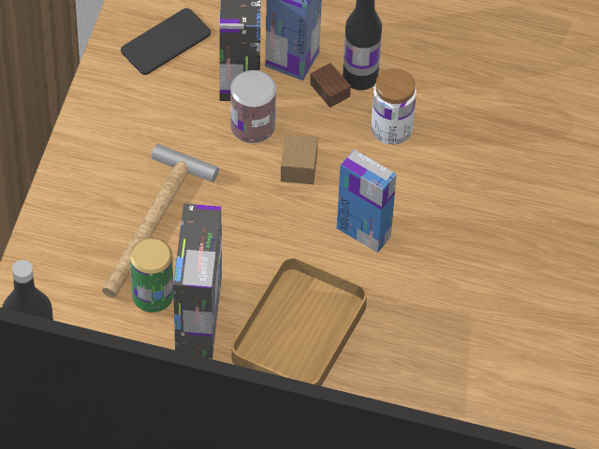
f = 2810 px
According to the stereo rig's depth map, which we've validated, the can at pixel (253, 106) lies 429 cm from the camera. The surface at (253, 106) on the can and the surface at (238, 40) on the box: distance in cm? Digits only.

10

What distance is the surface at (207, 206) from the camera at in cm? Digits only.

407

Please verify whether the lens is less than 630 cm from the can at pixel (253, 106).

yes

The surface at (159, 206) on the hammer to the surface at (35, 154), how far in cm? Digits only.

88

